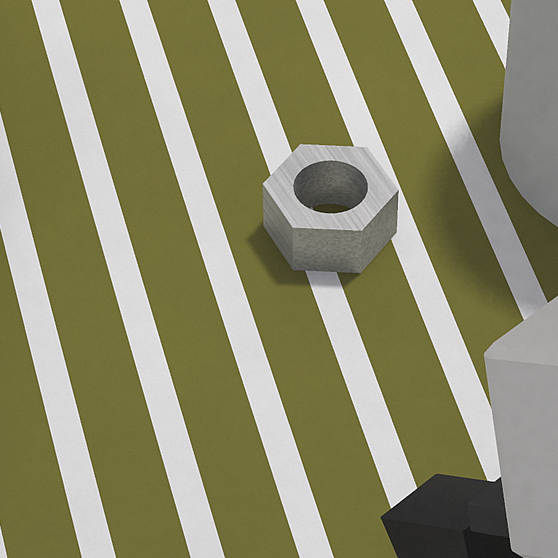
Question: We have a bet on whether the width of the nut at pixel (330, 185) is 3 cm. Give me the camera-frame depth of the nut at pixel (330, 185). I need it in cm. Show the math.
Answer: Physical size ≈ 3.7 cm
Opposite edges: (263, 205), (397, 211)
Apparent size = sqrt((397 - 263)^2 + (211 - 205)^2) = 134 px
Focal length ≈ 2420 px
Distance from the camera = focal length * physical size / apparent size = 2420 * 3.7 / 134 = 66.8 cm
